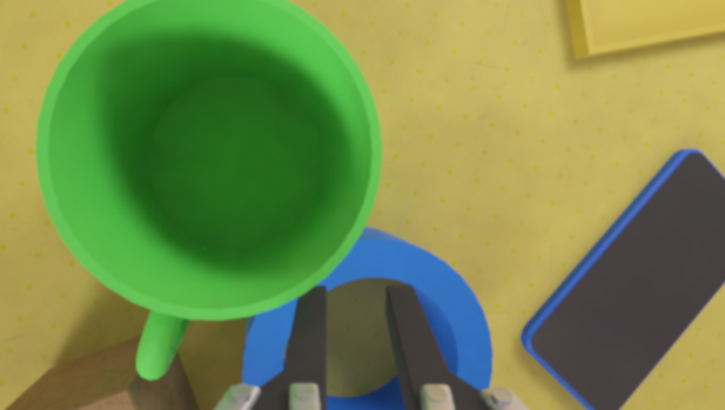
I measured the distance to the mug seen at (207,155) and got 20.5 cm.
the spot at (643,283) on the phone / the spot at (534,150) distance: 9.7 cm.
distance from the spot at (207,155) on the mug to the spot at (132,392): 10.8 cm.
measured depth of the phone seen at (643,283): 26.3 cm.
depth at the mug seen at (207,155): 20.5 cm.
